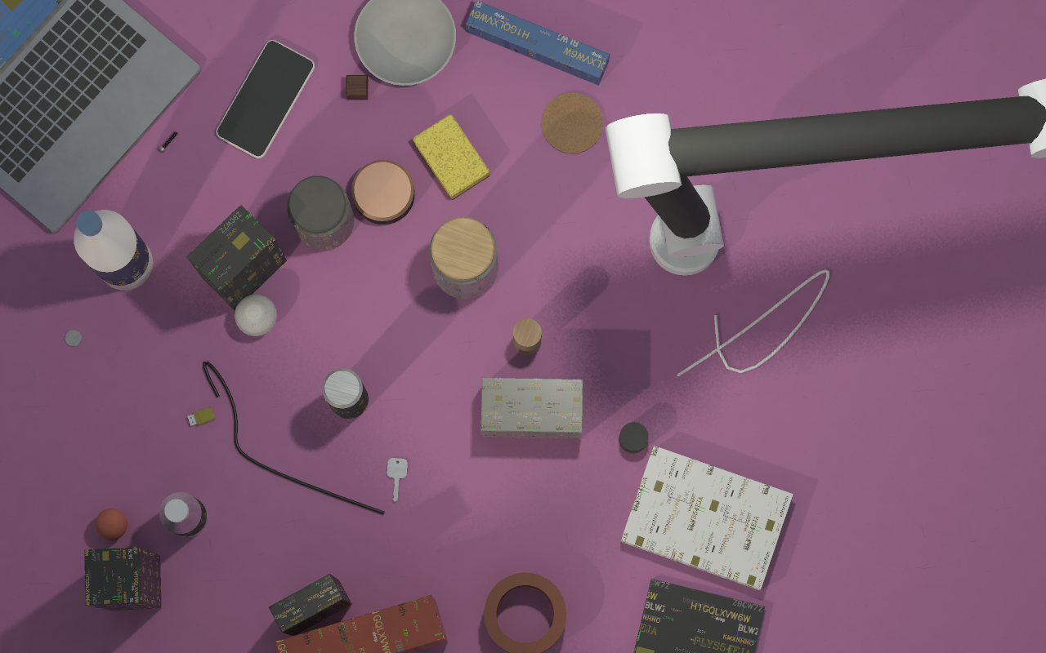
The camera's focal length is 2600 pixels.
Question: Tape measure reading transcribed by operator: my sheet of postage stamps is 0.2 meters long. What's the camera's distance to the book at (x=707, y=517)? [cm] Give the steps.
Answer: Real size: about 19.5 cm
Edge pixels: (637, 493), (776, 542)
Size in pixels = sqrt((776 - 637)^2 + (542 - 493)^2) = 147 px
Depth = focal length * real size / size in pixels = 2600 * 19.5 / 147 = 344.9 cm
